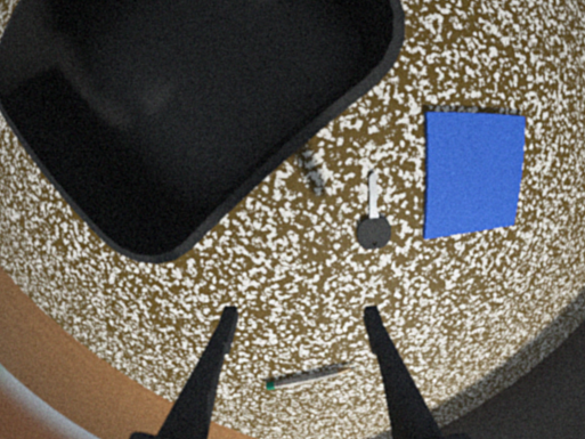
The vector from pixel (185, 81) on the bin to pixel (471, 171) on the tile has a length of 20 centimetres.
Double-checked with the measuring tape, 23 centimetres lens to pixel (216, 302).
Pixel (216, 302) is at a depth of 23 centimetres.
